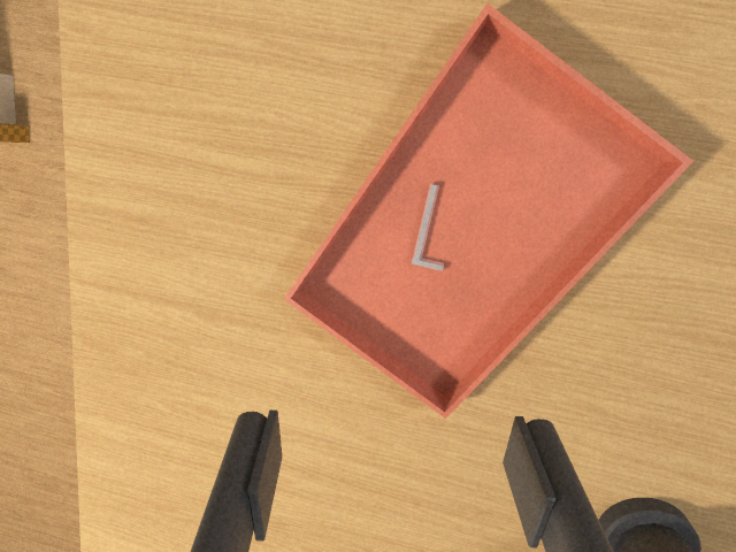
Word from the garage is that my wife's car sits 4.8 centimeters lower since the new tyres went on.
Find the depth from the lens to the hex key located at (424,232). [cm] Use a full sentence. The hex key located at (424,232) has a depth from the camera of 39.1 centimeters.
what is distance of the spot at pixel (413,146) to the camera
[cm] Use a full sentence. The distance between the lens and the spot at pixel (413,146) is 37.9 centimeters.
